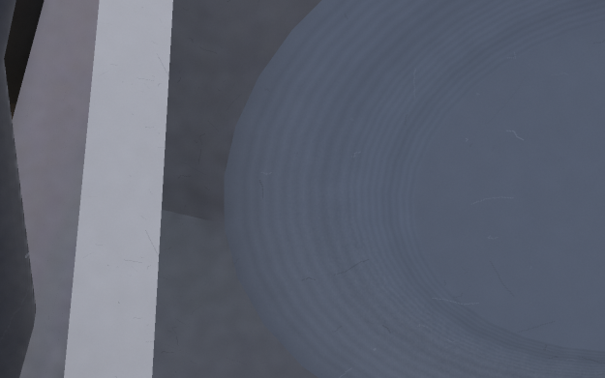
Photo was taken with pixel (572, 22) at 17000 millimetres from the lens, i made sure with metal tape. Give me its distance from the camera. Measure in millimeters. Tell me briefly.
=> I think there's been a mix-up: it looks like 815 millimetres, not 17000 millimetres.
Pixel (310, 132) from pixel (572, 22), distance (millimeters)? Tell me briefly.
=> 60 millimetres
